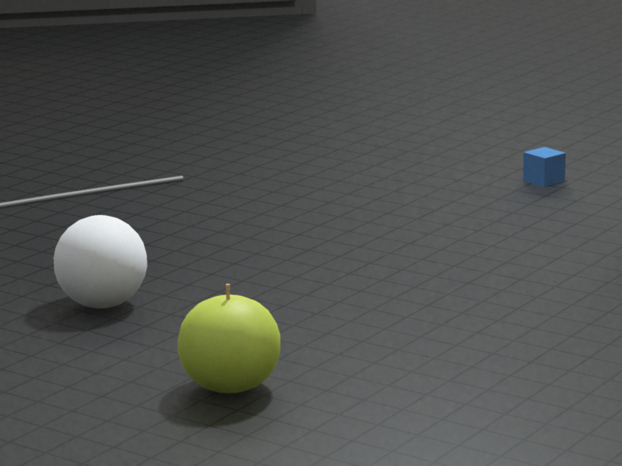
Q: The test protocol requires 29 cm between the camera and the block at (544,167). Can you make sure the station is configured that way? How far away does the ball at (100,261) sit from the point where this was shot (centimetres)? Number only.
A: 141
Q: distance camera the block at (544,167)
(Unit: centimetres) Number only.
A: 172
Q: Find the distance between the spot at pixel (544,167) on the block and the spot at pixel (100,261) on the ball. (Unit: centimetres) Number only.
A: 48
